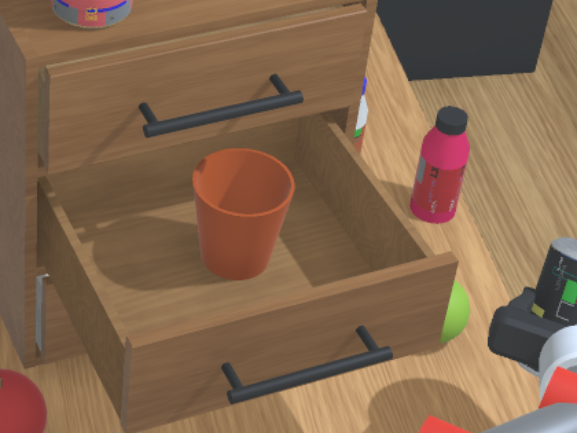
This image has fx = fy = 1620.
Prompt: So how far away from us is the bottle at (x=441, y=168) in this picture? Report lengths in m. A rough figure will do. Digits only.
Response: 1.6

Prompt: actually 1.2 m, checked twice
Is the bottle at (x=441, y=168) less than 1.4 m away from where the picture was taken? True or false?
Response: true

